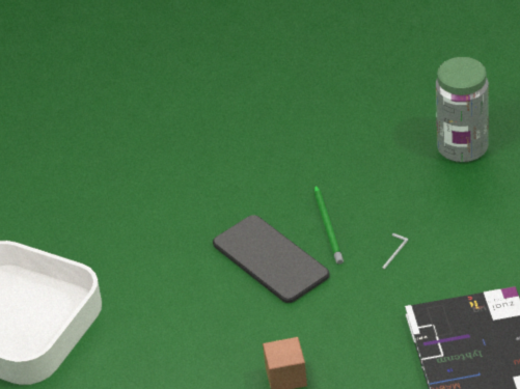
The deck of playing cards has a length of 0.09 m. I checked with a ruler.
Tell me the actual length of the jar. 0.14 m
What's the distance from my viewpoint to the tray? 2.51 m
